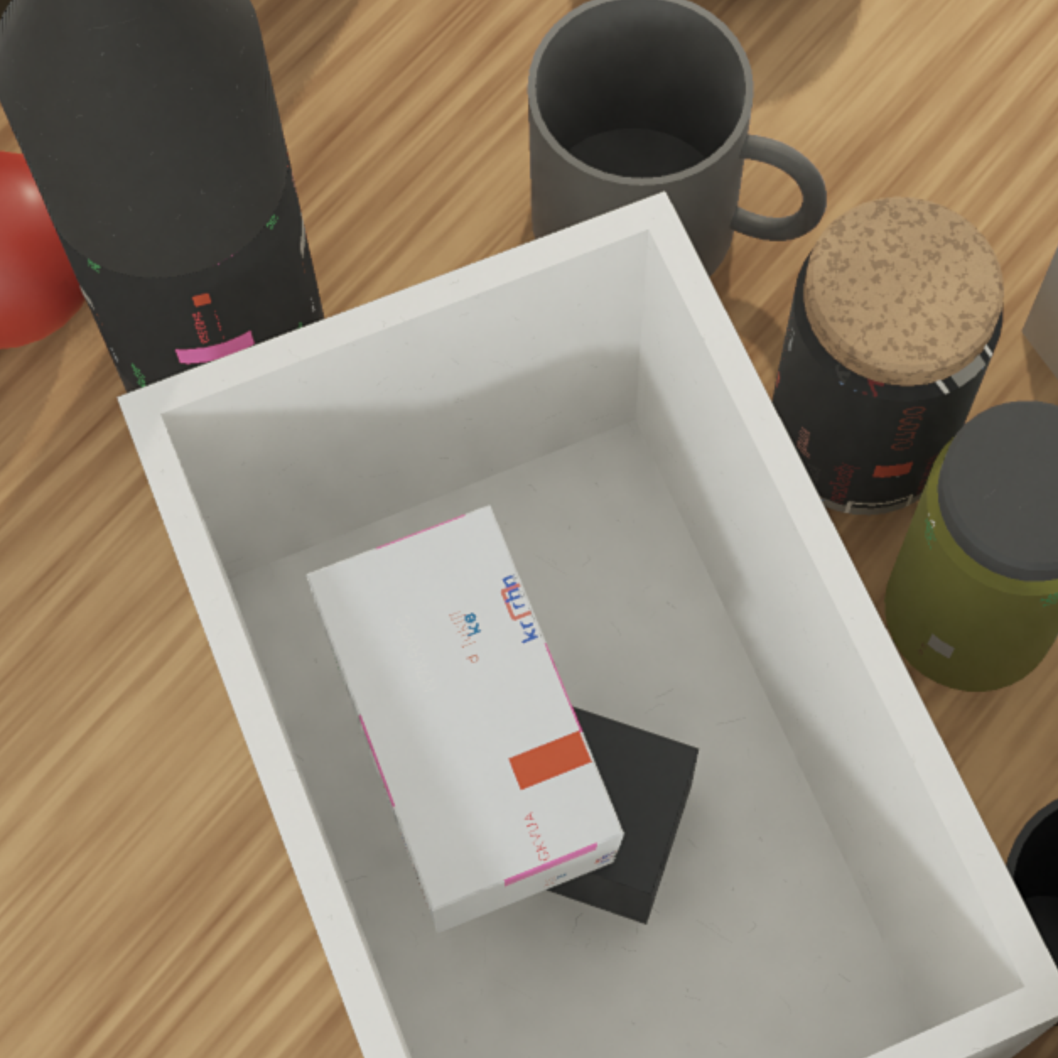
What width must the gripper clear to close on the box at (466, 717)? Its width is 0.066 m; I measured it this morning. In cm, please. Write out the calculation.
Physical size = 6.6 cm (given)
Answer: 6.6 cm
